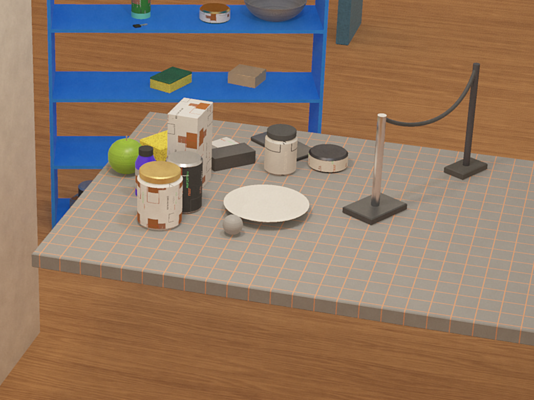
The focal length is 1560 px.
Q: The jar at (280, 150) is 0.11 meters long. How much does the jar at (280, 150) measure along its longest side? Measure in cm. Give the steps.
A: True size = 11.0 cm (as stated)
Answer: 11.0 cm
